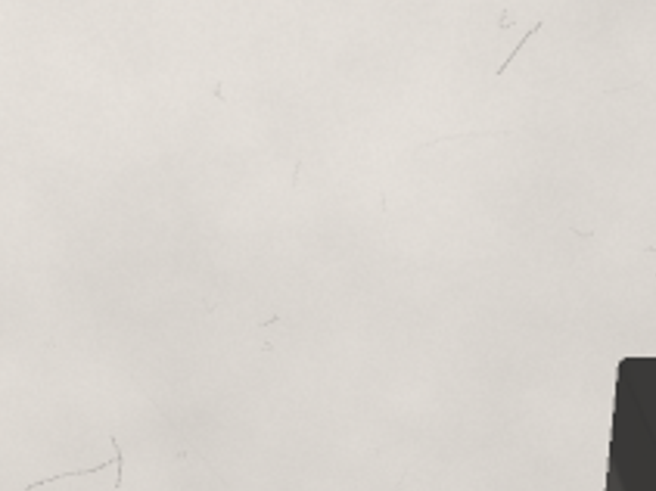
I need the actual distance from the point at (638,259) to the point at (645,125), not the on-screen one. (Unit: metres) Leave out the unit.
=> 0.025
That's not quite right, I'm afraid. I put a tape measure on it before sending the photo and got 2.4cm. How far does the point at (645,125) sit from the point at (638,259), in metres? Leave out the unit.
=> 0.024
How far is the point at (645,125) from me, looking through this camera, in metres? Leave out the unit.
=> 0.171
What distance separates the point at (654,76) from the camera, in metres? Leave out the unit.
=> 0.168
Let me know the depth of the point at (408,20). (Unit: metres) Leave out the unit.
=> 0.165
